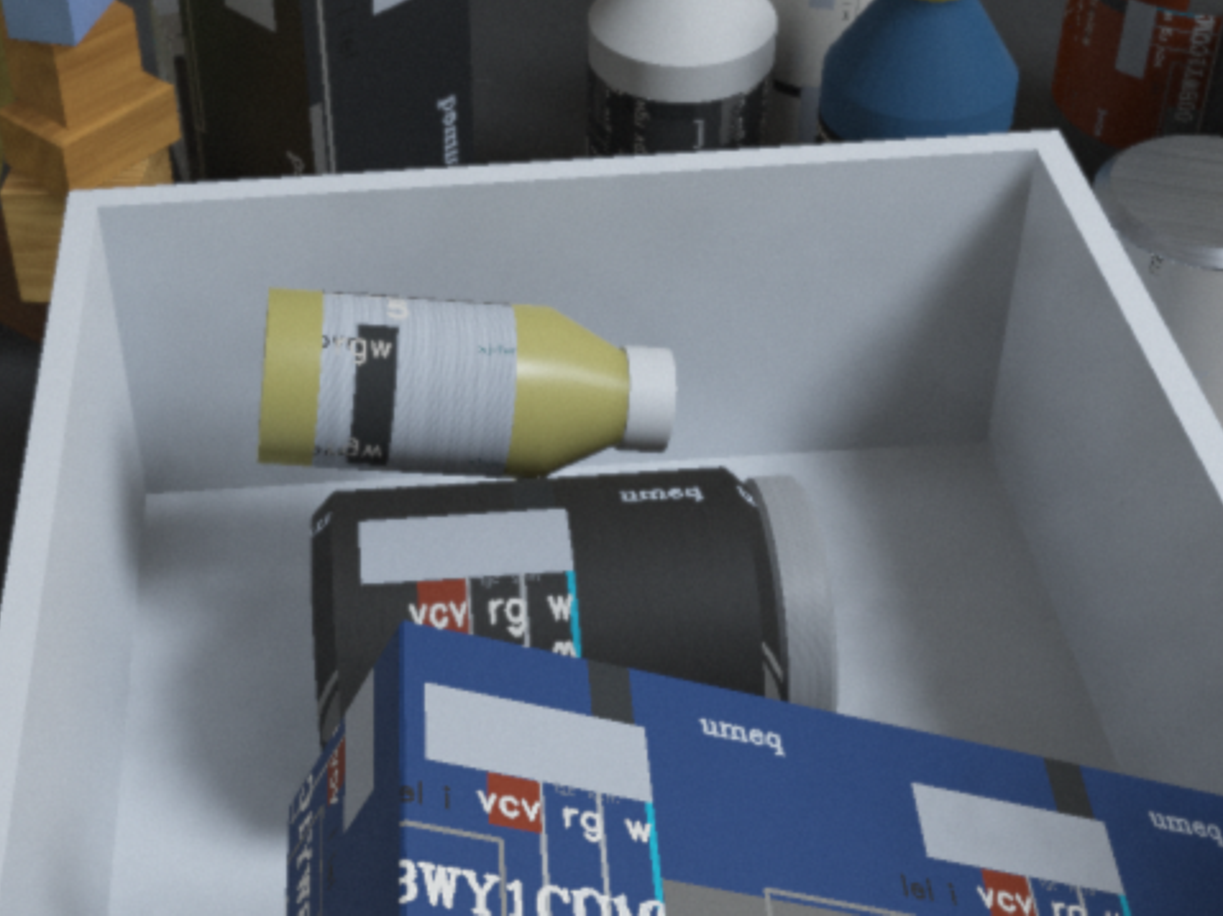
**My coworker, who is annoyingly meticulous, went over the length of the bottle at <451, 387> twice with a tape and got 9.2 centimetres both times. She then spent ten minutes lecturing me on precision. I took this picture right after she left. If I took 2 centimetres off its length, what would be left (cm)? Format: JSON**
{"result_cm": 7.2}

